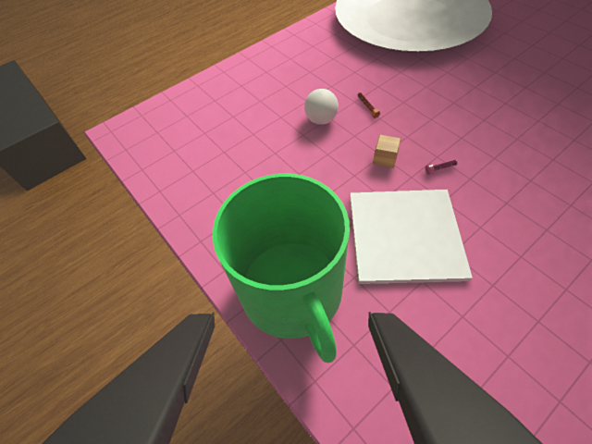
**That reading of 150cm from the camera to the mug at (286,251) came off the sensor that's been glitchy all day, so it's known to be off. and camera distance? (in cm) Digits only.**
35.1

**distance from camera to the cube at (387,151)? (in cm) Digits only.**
38.7

